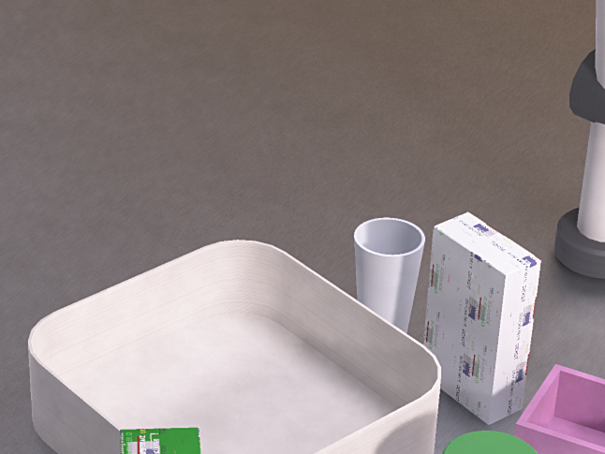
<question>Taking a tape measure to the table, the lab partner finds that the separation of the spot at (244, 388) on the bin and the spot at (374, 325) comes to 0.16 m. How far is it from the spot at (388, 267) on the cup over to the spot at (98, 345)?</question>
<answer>It comes to 0.33 m.</answer>
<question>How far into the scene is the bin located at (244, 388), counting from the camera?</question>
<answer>It's 2.08 m away.</answer>
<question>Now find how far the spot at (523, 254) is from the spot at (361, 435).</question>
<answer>It comes to 0.26 m.</answer>
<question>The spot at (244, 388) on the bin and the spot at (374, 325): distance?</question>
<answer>Straight line: 0.16 m.</answer>
